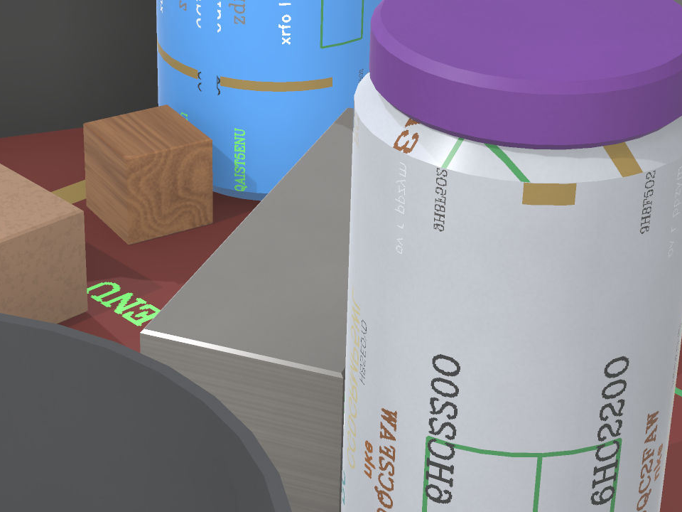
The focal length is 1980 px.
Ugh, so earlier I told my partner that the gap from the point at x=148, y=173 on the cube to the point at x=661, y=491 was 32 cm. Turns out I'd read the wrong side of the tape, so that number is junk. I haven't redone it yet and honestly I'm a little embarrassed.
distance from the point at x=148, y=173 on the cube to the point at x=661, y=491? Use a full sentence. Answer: A straight line from the point at x=148, y=173 on the cube to the point at x=661, y=491 would be 23.8 cm long.
